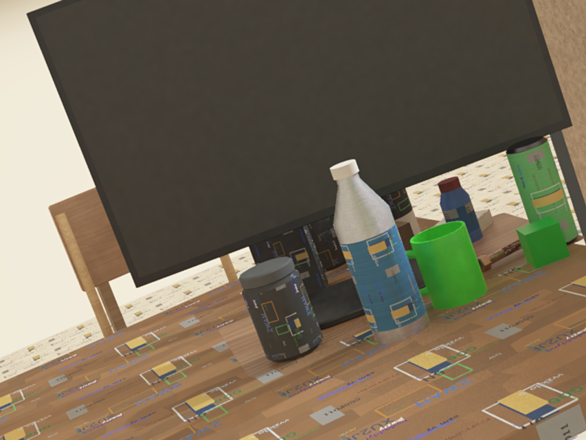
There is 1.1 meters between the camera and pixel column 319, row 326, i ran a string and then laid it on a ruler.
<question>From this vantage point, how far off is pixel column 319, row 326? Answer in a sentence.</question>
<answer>Seen from the camera, pixel column 319, row 326 lies at a depth of 1.1 meters.</answer>
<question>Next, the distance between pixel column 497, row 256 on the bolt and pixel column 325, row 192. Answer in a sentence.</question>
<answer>The distance from pixel column 497, row 256 on the bolt to pixel column 325, row 192 is 0.2 meters.</answer>
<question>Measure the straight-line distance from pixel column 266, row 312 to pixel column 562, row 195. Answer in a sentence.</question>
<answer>Pixel column 266, row 312 and pixel column 562, row 195 are 0.3 meters apart.</answer>
